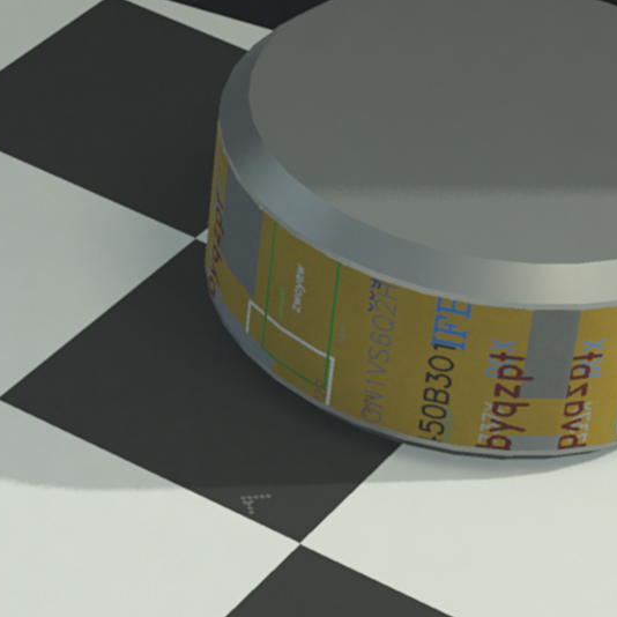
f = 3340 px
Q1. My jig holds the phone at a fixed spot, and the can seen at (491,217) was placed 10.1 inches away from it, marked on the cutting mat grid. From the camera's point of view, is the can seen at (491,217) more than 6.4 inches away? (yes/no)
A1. yes

